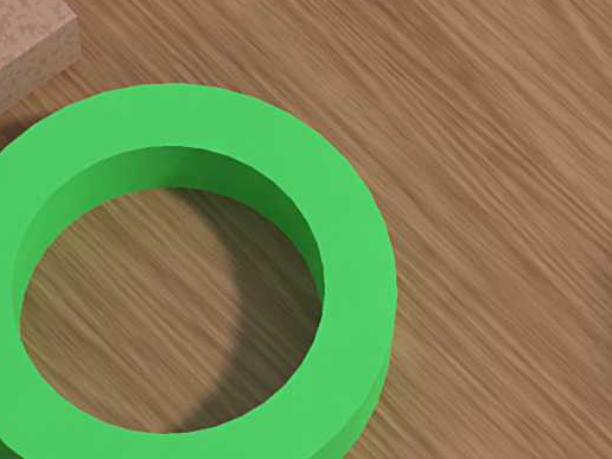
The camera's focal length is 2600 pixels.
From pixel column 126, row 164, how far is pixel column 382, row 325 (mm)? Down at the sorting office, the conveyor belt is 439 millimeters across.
approx 79 mm
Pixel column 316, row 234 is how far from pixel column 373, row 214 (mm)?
approx 15 mm
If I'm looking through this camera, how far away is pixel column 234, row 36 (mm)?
Its depth is about 686 mm.
